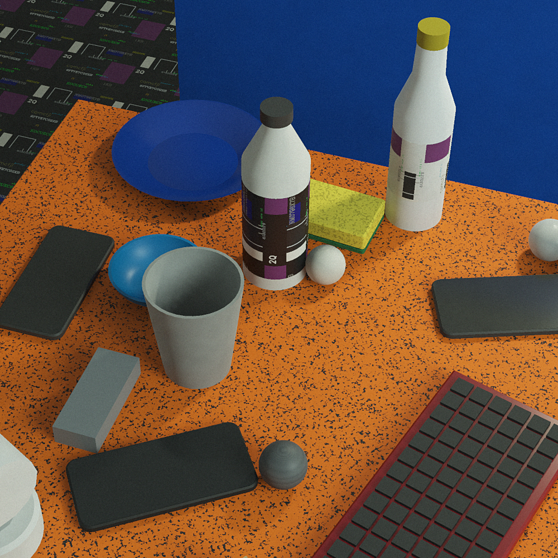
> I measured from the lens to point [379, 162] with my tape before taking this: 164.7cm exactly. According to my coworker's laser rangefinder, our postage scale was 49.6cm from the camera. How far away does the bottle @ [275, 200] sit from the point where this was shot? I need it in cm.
It's 106.9cm away.
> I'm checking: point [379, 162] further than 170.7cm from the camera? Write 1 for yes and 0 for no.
0
